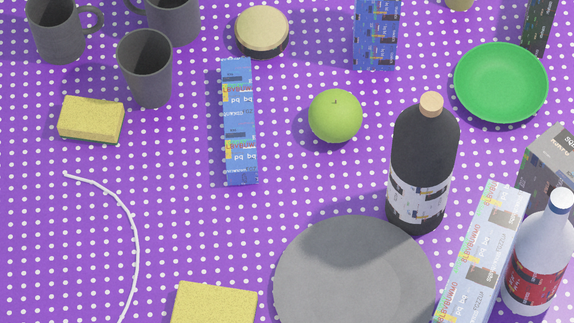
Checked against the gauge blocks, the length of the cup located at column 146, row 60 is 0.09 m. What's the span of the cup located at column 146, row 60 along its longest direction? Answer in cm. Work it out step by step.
Real size ≈ 9.0 cm, as given
So the length is 9.0 cm.
